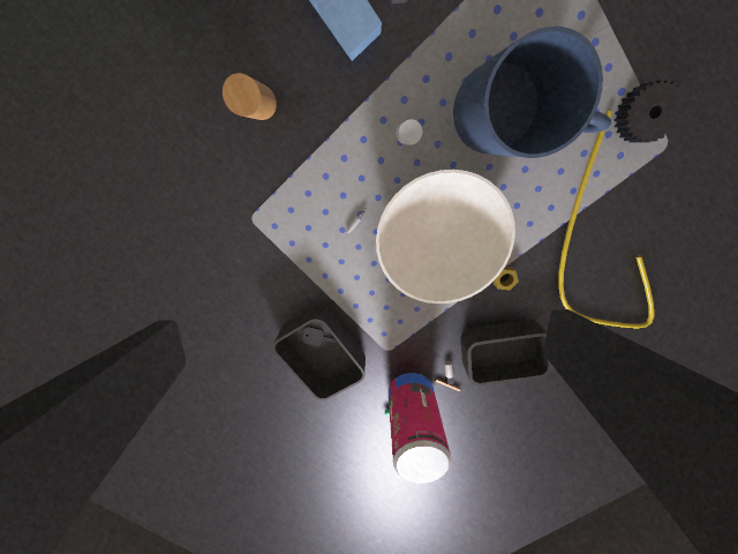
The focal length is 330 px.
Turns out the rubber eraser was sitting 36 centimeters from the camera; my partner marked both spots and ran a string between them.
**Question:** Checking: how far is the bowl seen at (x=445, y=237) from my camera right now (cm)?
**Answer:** 38.7

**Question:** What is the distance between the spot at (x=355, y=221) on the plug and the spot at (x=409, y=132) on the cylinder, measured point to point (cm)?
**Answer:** 11.1

